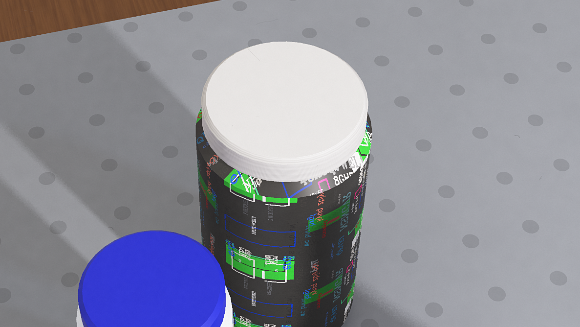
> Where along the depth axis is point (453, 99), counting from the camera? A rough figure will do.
~71 cm.
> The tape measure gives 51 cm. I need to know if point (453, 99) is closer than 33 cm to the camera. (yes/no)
No.
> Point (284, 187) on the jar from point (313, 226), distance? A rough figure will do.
~2 cm.
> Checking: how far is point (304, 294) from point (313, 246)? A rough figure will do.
~3 cm.
